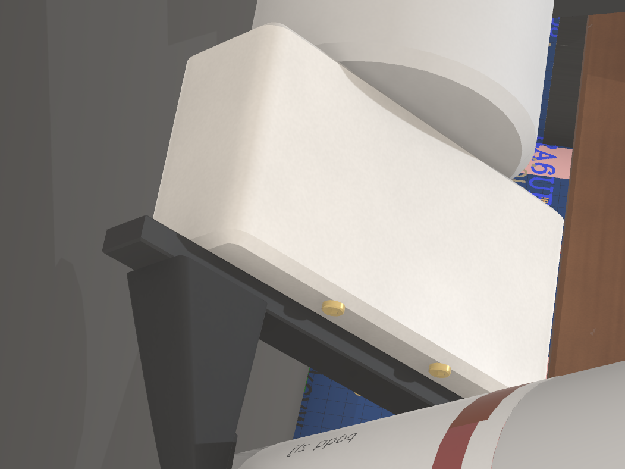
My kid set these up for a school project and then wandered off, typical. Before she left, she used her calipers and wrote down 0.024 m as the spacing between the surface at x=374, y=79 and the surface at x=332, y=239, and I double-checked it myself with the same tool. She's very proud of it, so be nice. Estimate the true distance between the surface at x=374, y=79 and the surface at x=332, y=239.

Straight line: 0.024 m.

